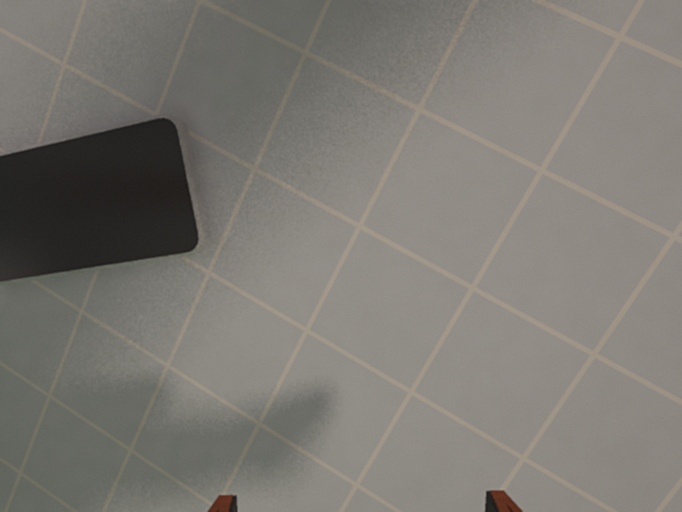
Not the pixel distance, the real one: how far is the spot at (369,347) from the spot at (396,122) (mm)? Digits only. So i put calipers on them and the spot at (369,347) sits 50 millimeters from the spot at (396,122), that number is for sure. 50
